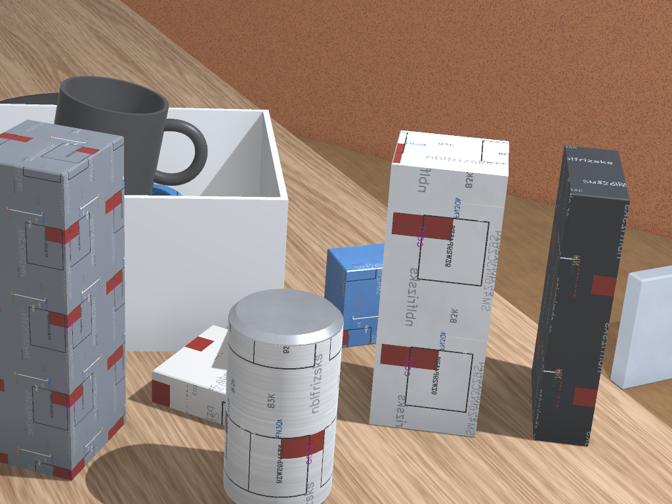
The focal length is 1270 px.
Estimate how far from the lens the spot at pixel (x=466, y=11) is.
348.8cm from the camera.

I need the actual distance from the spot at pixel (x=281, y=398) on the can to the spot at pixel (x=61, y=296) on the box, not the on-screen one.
Just about 13.8cm.

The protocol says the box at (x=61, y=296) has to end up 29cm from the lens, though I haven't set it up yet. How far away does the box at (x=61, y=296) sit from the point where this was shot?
It's 71.8cm away.

